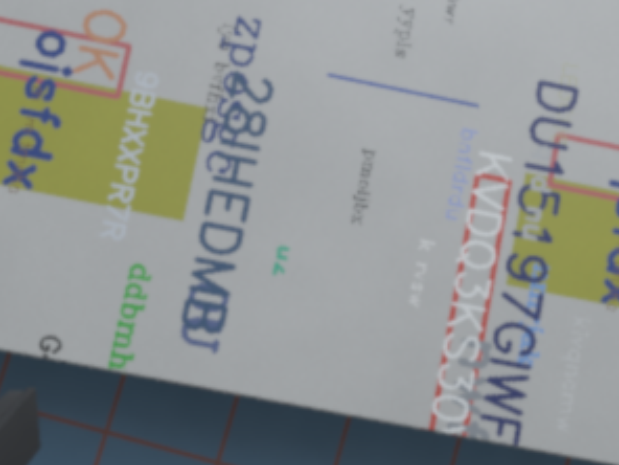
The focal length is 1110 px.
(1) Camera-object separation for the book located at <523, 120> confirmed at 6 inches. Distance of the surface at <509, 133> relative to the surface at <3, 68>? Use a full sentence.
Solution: Between the surface at <3, 68> and the surface at <509, 133>, the distance is 3 inches.
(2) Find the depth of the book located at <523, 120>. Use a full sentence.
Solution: The scene depth at the book located at <523, 120> is 6 inches.
